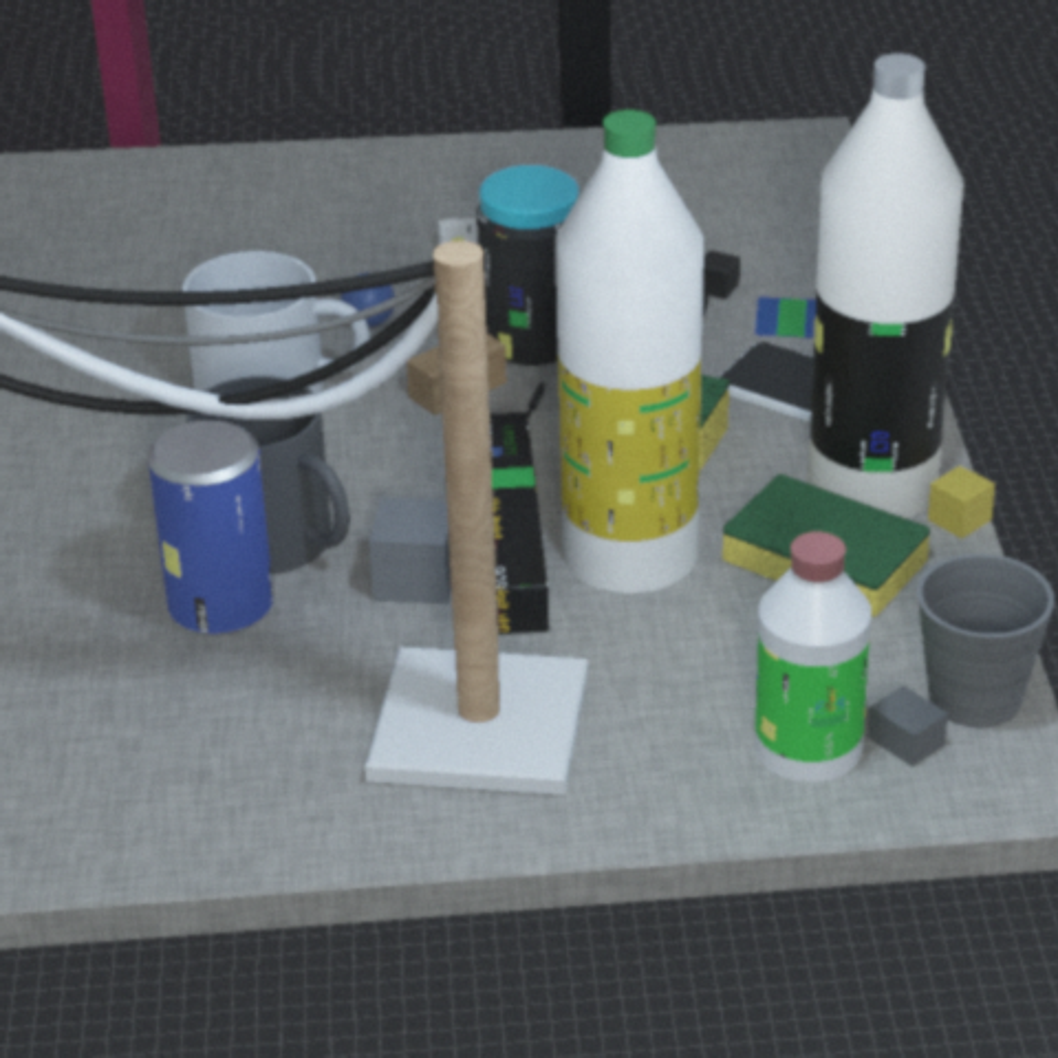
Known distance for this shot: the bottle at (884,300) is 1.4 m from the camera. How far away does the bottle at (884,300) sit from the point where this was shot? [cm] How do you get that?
Depth: about 140.0 cm (from the question)
There's nothing to calculate: the depth is 140.0 cm.
